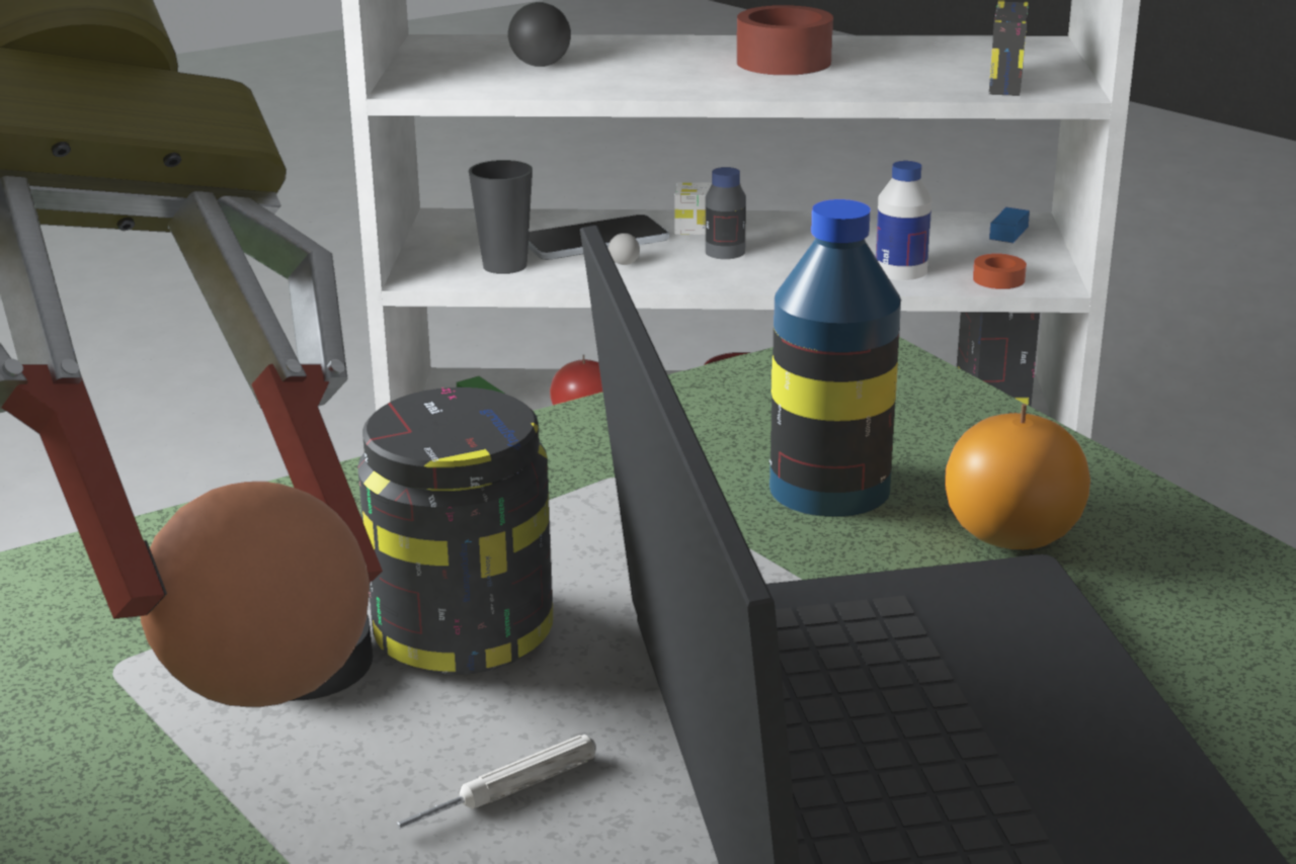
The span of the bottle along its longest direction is 171 mm.
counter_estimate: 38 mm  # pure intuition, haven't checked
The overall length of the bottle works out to 171 mm.
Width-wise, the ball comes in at 50 mm.
